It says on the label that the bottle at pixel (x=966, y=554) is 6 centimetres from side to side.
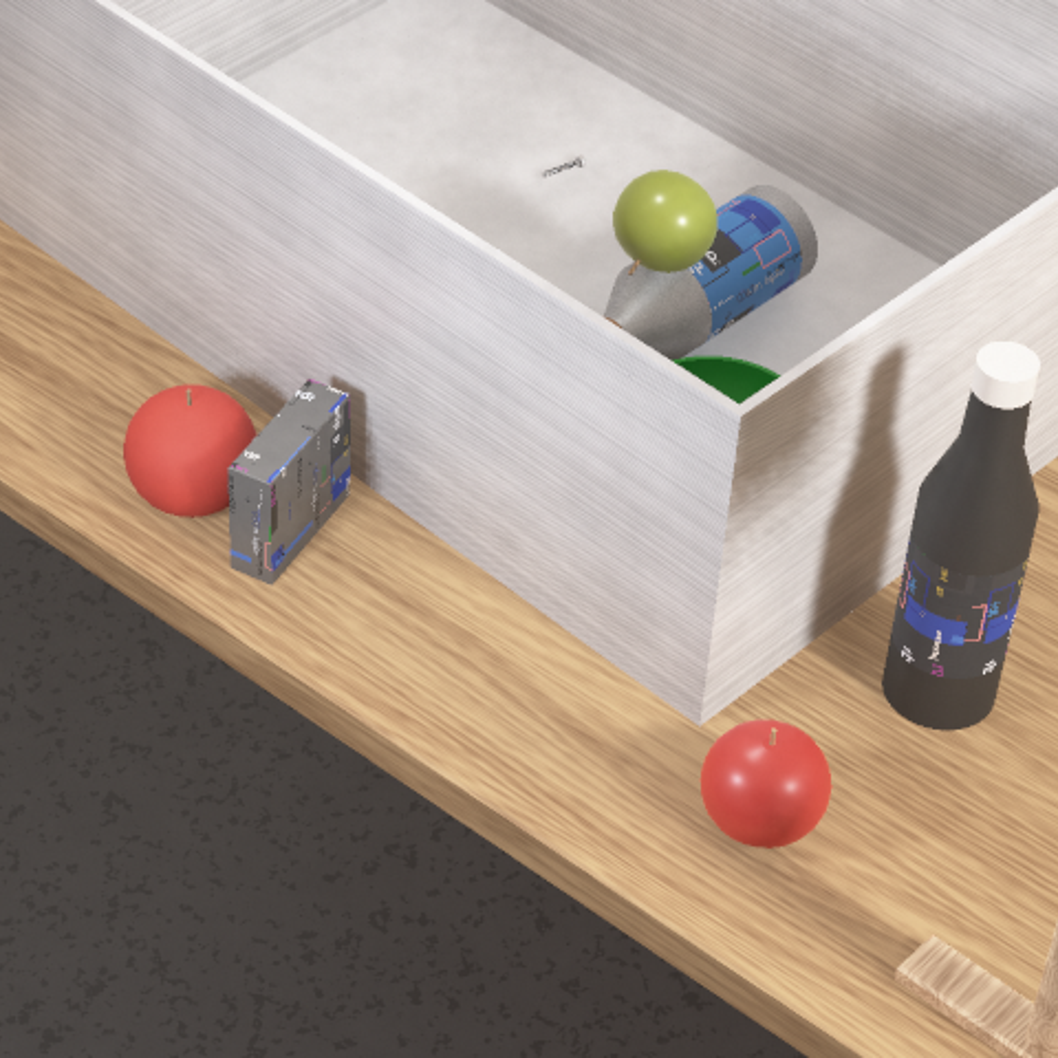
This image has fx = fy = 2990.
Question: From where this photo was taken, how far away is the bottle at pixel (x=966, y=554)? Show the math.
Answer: Actual span = 6.0 cm (as stated)
Opposite edges: (914, 522), (1030, 548)
Span in pixels = √((1030 − 914)² + (548 − 522)²) = 119 px
Depth = focal length × actual span ÷ span in pixels = 2990 × 6.0 ÷ 119 = 150.8 cm
